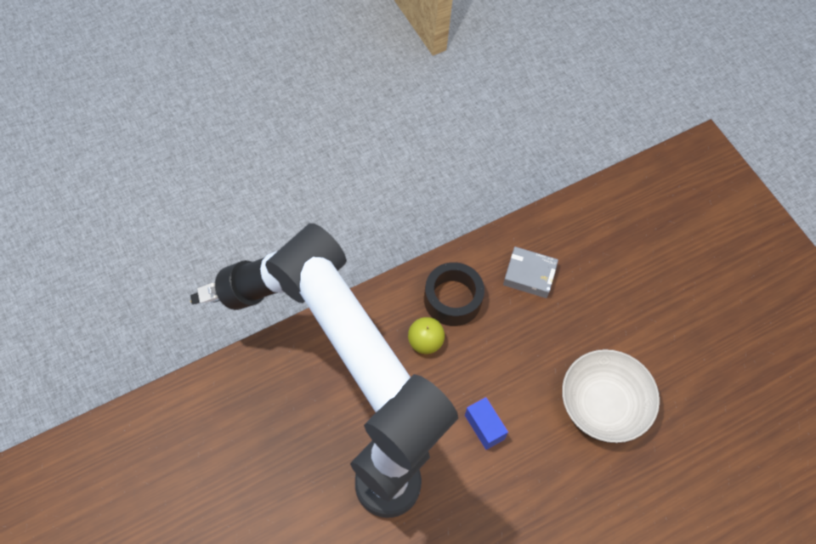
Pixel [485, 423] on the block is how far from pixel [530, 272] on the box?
About 1 foot
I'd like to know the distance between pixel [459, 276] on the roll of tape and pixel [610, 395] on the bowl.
About 1.1 feet
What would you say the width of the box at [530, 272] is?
About 0.3 feet
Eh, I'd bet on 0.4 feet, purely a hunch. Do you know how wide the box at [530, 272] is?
About 0.3 feet
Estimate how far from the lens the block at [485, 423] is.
About 5.4 feet
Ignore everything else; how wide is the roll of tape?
About 0.4 feet
